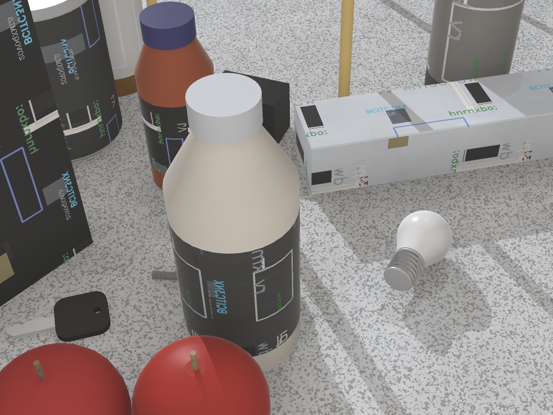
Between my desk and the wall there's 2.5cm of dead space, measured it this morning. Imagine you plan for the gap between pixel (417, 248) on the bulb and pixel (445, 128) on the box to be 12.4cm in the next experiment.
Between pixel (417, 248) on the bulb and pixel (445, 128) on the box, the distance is 9.2cm.
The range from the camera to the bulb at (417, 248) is 40.8cm.
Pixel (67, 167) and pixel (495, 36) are 28.5cm apart.
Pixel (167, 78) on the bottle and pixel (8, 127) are 9.4cm apart.
